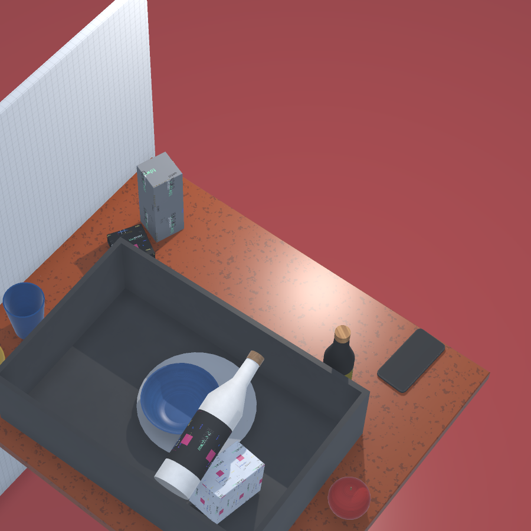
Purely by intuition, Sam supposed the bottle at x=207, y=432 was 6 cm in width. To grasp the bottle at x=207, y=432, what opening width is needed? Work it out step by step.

Distance from the camera: about 273.5 cm
Edge pixels: (197, 411), (230, 432)
Apparent size = sqrt((230 - 197)^2 + (432 - 411)^2) = 39 px
Focal length: about 1480 px
Actual size = distance from the camera * apparent size / focal length = 273.5 * 39 / 1480 = 7.2 cm
